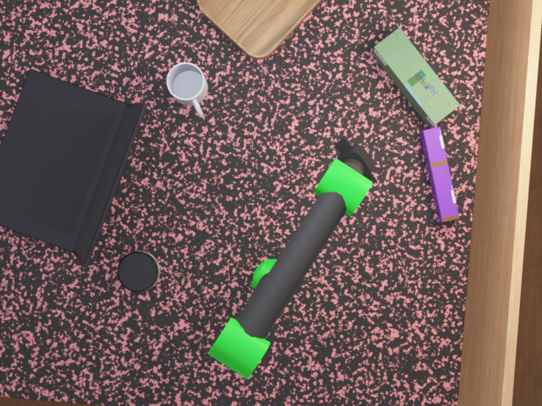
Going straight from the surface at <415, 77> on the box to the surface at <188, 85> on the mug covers 1.5 feet.
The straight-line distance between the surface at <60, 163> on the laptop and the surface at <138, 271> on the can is 0.9 feet.
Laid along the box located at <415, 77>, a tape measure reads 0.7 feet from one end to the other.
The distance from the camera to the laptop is 7.5 feet.
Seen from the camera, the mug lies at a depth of 7.5 feet.
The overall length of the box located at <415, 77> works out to 0.7 feet.
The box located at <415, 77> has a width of 0.3 feet.
